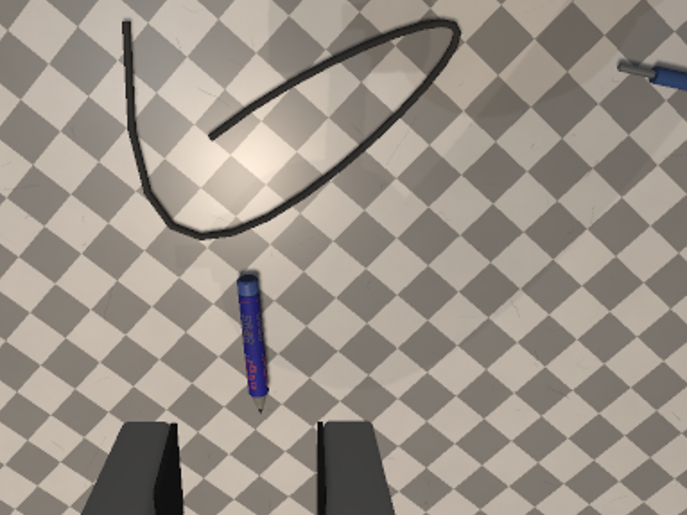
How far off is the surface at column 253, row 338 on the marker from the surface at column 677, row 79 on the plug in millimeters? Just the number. 249
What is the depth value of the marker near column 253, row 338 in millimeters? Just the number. 373
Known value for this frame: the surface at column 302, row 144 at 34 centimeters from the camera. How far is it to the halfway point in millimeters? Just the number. 170
